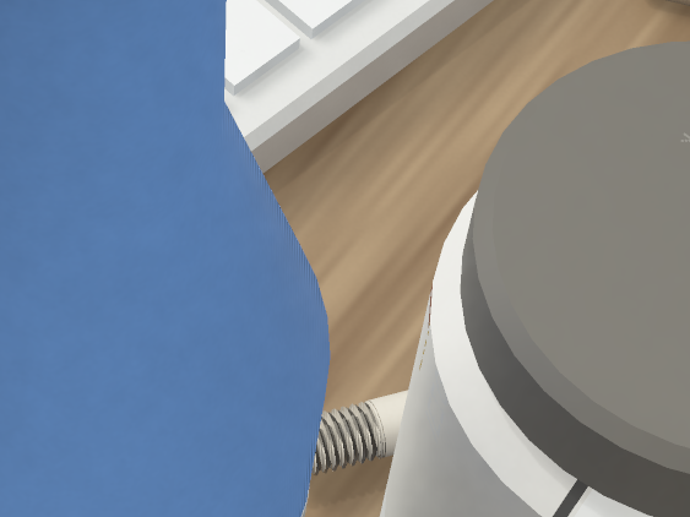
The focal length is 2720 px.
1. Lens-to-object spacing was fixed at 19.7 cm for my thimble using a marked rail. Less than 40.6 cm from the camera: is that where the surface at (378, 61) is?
No.
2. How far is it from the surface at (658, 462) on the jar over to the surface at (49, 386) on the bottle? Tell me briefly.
They're about 7.5 cm apart.
